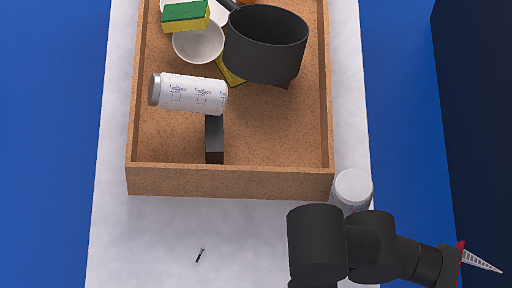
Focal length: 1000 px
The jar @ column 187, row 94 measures 0.2 feet across.
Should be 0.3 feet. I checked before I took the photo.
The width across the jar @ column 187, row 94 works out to 0.3 feet.
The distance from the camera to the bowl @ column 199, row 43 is 9.1 feet.
